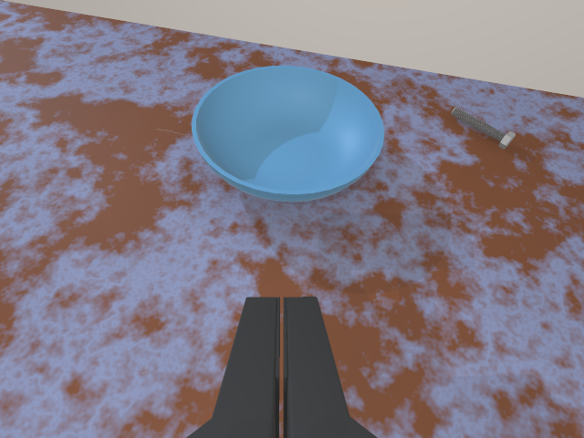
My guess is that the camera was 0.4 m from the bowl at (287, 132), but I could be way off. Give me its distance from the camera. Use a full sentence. Relative to the camera, the bowl at (287, 132) sits at a depth of 0.3 m.
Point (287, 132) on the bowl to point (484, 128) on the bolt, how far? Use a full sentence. The segment joining point (287, 132) on the bowl and point (484, 128) on the bolt has a length of 0.17 m.
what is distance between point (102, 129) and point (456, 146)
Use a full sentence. The segment joining point (102, 129) and point (456, 146) has a length of 0.29 m.
